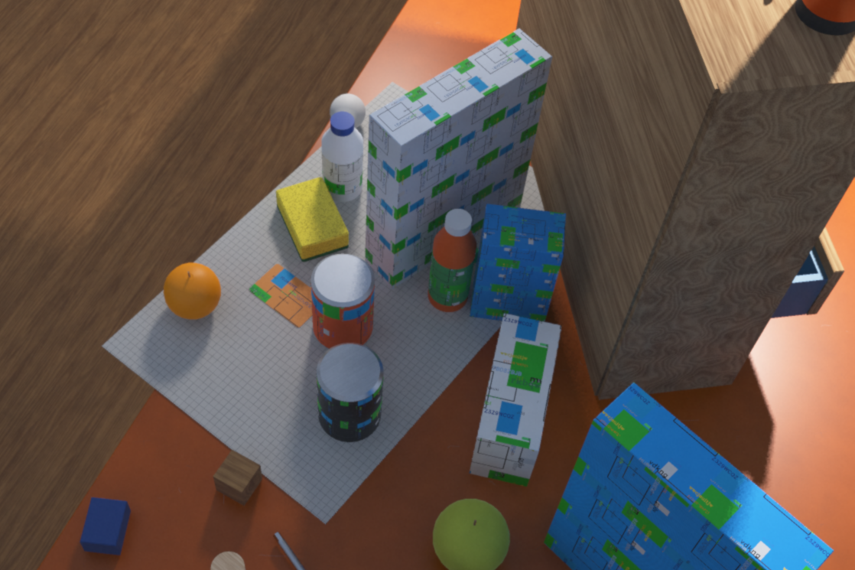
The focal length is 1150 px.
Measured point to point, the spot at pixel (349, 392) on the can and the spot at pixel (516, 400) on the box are 0.18 m apart.
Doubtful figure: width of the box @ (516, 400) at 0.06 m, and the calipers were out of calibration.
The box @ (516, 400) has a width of 0.07 m.
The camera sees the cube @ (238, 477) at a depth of 1.27 m.
